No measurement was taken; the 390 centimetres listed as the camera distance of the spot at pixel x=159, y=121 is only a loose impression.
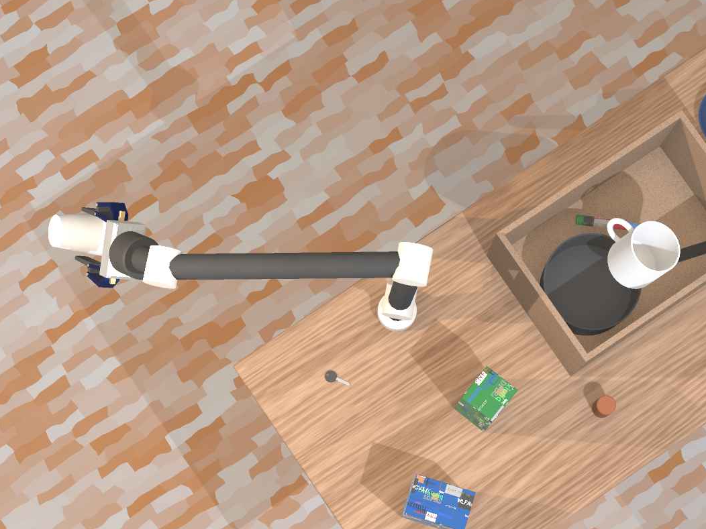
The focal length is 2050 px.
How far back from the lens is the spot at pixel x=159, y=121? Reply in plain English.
Maybe 458 centimetres.
